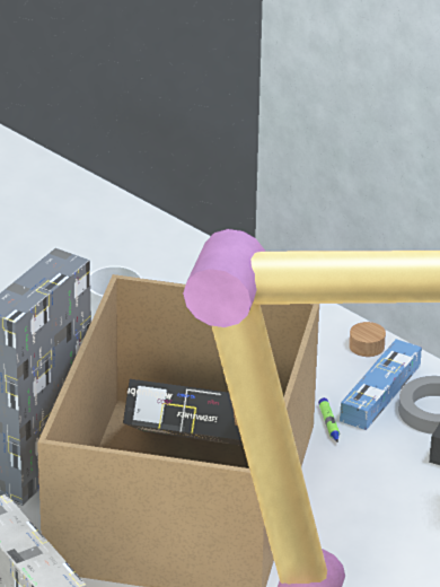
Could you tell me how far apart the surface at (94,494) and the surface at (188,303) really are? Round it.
I'd say 0.5 meters.
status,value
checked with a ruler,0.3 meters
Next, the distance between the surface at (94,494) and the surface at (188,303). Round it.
It comes to 0.3 meters.
